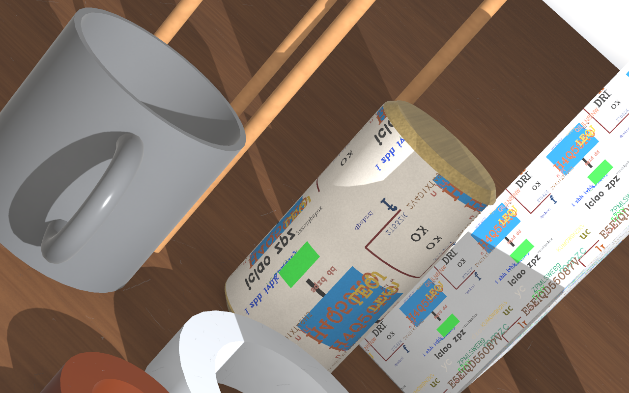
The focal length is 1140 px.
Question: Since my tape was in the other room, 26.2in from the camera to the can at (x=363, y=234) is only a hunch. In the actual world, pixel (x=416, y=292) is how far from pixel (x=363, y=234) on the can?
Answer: 4.2in

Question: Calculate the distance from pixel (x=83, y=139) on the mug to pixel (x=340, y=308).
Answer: 5.7in

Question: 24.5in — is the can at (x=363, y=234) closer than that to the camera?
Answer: yep

